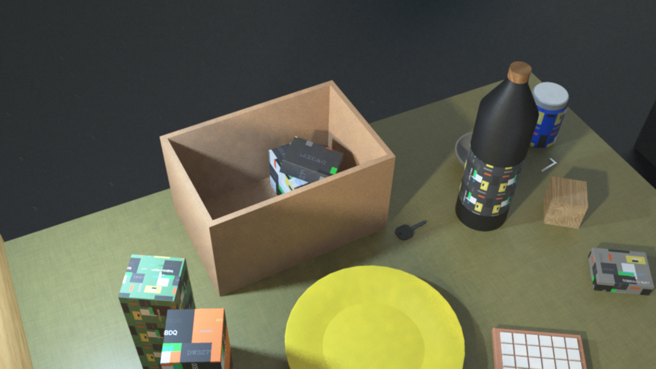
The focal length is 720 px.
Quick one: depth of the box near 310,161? 114.5 centimeters
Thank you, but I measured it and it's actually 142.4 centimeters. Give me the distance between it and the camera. 142.4 centimeters
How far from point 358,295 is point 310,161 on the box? 27.9 centimeters
